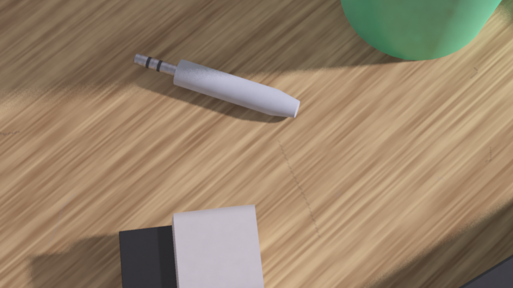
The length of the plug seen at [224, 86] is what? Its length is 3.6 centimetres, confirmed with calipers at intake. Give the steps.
Physical size = 3.6 cm, as given
Answer: 3.6 cm
